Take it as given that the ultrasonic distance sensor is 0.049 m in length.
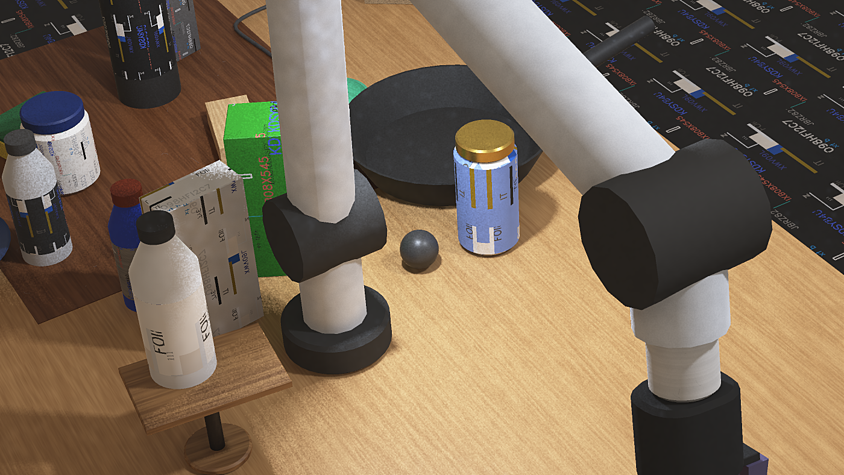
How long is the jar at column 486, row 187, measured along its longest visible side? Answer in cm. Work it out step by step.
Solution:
Distance ≈ 160.6 cm
Opposite edges: (483, 119), (490, 255)
Apparent size = √((490 − 483)² + (255 − 119)²) = 136 px
Focal length ≈ 1590 px
Real size = distance × apparent size ÷ focal length = 160.6 × 136 ÷ 1590 = 13.7 cm
